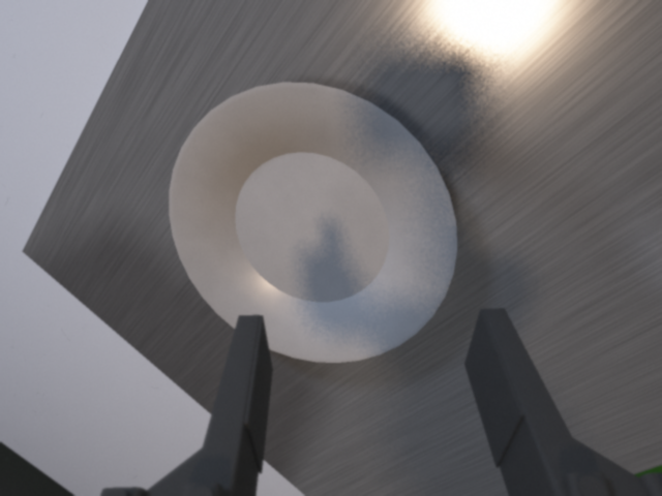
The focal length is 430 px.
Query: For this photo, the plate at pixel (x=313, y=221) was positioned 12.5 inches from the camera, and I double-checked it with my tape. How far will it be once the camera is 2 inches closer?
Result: 10.5 inches
